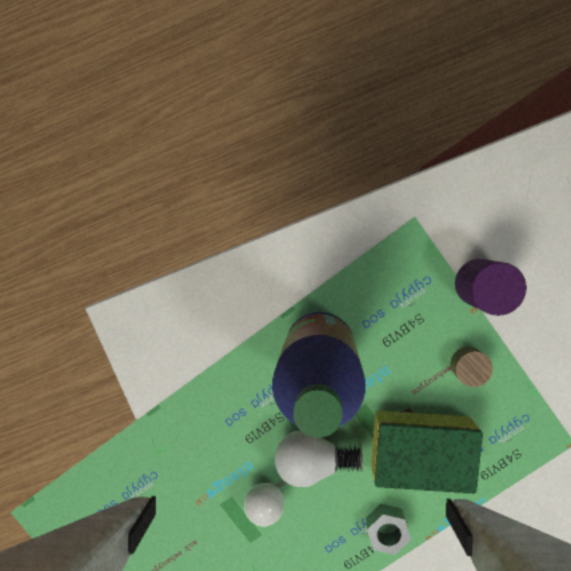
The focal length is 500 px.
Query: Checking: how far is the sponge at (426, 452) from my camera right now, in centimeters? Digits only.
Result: 45
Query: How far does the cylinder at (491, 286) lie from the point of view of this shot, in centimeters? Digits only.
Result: 41.1
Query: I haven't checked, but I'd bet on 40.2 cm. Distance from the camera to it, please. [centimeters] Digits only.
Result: 41.1
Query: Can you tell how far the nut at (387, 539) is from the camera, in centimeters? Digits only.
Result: 49.2
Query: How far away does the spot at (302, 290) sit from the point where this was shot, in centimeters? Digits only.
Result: 48.3
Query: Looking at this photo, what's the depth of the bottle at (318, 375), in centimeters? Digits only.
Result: 32.6
